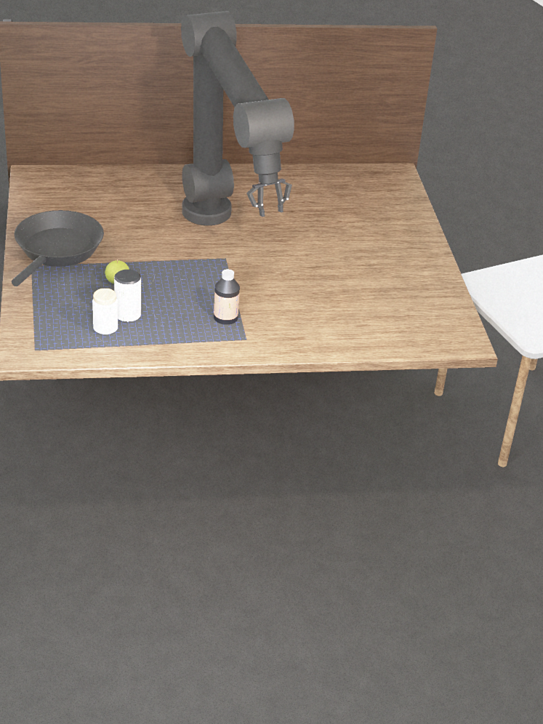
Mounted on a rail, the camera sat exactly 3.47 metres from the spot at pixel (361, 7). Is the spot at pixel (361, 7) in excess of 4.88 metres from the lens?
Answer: no
